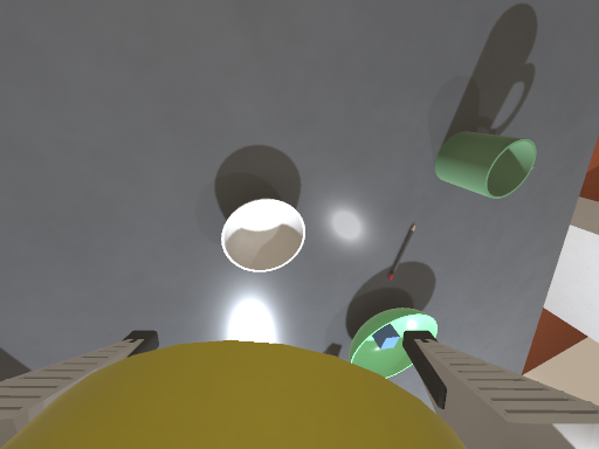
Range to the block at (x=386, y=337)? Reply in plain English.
Maybe 17.8 in.
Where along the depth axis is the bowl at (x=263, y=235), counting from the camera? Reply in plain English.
Depth: 12.1 in.
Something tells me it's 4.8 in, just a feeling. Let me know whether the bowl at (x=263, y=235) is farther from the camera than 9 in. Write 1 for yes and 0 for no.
1
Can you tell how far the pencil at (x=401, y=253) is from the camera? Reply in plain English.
It's 15.7 in away.
